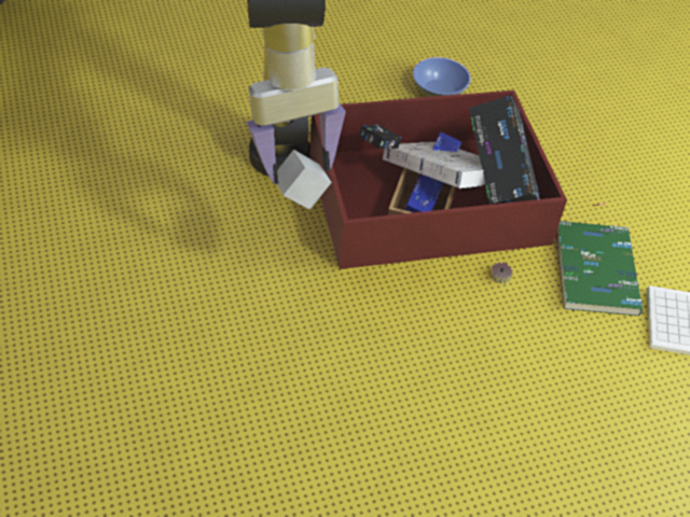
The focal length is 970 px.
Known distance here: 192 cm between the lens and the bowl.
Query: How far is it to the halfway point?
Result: 96 cm
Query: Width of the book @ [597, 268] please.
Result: 13 cm
